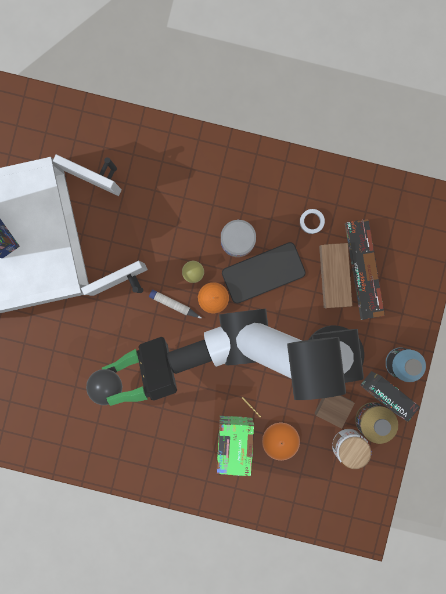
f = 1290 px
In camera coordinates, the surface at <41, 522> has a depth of 10.2 ft.
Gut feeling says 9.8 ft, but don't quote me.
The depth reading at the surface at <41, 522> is 10.2 ft.
